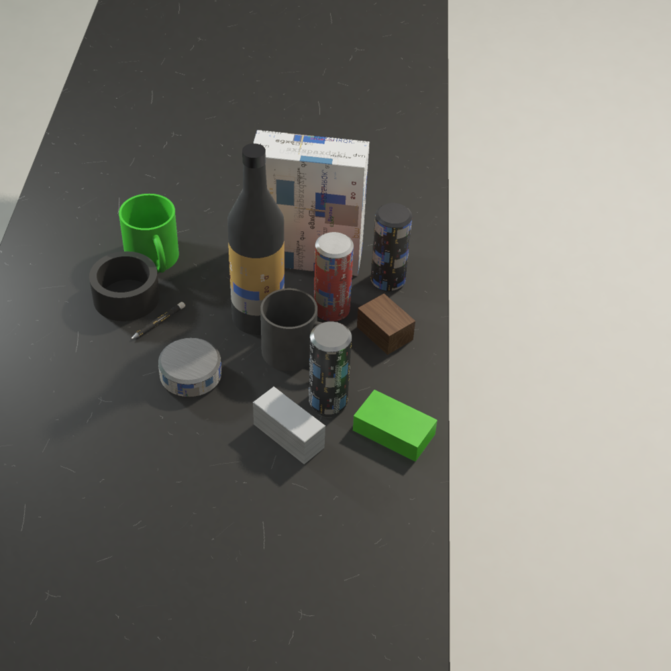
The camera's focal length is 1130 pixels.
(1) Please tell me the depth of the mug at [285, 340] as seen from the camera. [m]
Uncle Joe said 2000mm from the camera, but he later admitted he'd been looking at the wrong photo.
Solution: 1.54 metres from the camera.
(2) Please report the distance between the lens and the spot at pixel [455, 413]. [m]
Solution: 2.55 metres or so.
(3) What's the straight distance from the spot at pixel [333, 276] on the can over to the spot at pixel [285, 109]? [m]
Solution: Straight line: 0.54 metres.
